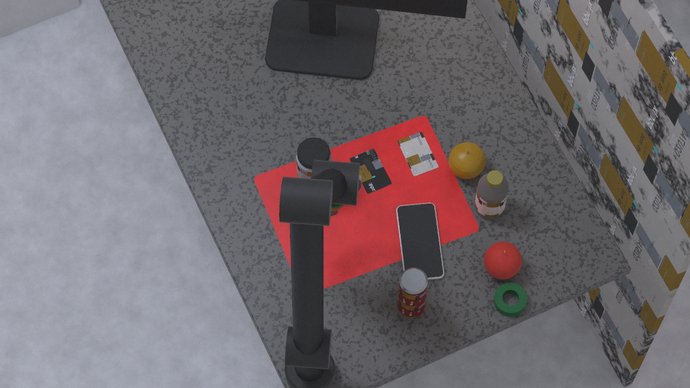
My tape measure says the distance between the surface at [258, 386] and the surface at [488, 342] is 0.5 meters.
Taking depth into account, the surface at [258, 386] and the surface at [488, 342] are 0.5 meters apart.
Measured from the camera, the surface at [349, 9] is 3.05 meters away.
